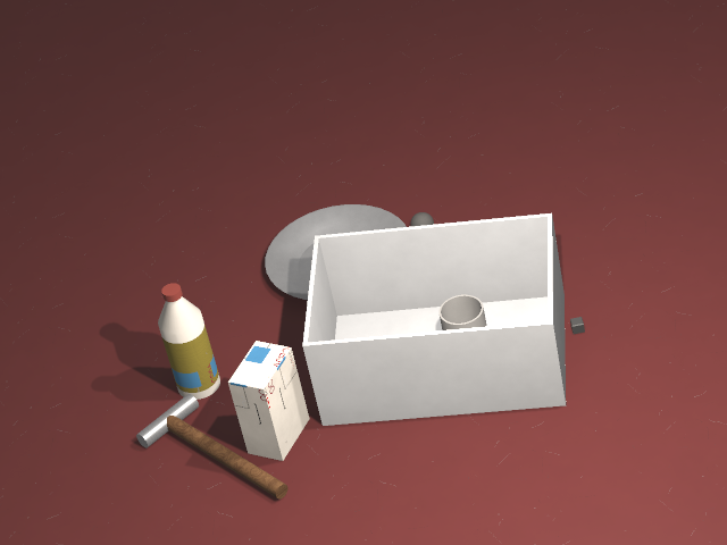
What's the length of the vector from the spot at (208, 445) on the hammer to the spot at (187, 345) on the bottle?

It's about 0.16 metres.

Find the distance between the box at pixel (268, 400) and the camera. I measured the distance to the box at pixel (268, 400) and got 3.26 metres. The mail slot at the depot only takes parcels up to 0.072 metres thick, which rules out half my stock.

Depth: 3.26 metres.

